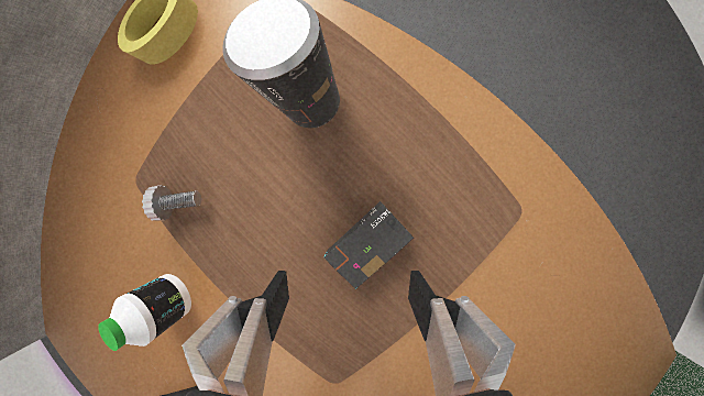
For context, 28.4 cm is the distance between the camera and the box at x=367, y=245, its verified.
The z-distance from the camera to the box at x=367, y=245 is 28.4 cm.
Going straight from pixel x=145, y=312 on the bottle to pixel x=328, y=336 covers 24.9 cm.
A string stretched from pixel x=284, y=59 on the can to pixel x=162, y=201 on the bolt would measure 27.6 cm.
